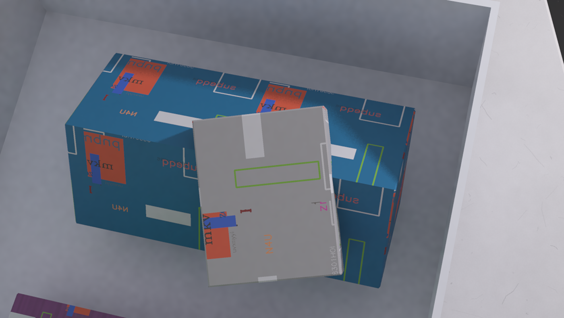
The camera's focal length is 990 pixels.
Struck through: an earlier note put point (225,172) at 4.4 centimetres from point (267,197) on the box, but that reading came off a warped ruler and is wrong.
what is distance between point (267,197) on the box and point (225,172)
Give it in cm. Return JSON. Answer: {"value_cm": 2.5}
